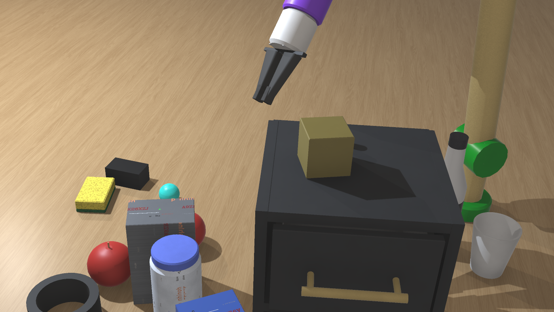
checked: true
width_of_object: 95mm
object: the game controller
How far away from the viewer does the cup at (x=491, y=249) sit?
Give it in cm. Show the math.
Physical size ≈ 6.9 cm
Edge pixels: (472, 235), (511, 254)
Apparent size = √((511 - 472)² + (254 - 235)²) = 43 px
Focal length ≈ 630 px
Depth = focal length × physical size / apparent size = 630 × 6.9 / 43 = 101.1 cm
